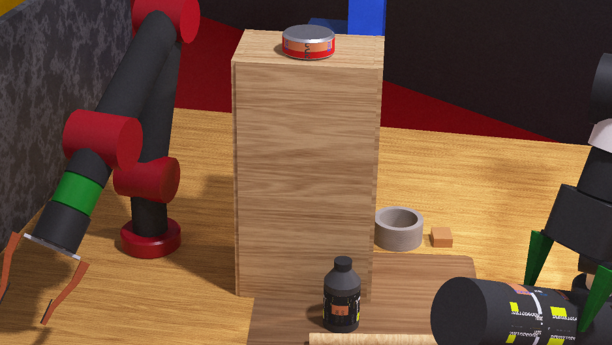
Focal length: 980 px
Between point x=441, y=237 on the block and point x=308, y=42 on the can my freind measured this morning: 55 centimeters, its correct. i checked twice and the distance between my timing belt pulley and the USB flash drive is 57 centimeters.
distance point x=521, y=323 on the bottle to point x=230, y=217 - 100 centimeters
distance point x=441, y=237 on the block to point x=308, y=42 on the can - 55 centimeters
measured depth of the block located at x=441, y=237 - 189 centimeters
